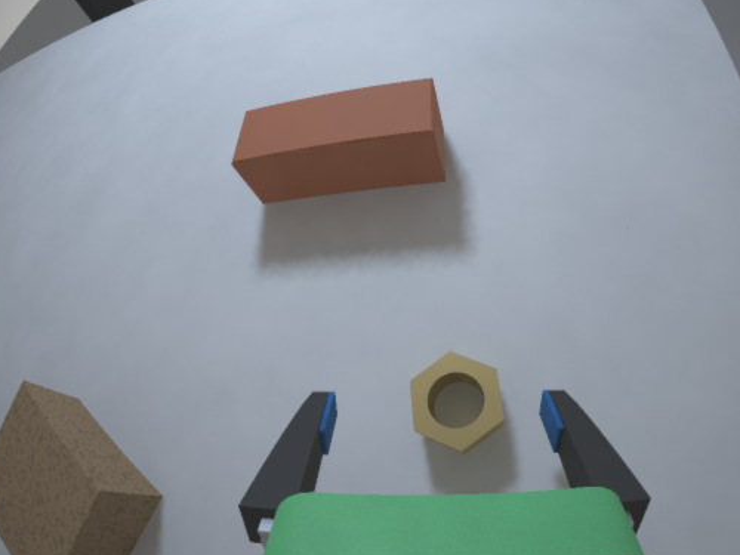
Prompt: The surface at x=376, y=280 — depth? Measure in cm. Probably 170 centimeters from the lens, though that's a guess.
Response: 25.5 centimeters

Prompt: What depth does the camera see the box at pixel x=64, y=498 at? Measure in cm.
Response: 19.5 centimeters

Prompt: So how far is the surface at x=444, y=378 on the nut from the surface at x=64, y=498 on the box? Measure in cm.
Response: 20.4 centimeters

